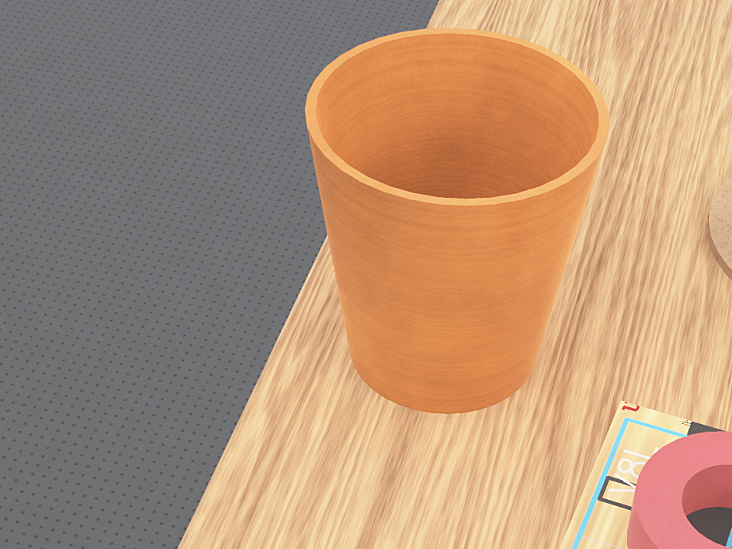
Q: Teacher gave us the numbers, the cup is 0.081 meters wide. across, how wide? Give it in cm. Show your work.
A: Physical span = 8.1 cm (your figure)
There's nothing to calculate: the width is 8.1 cm.
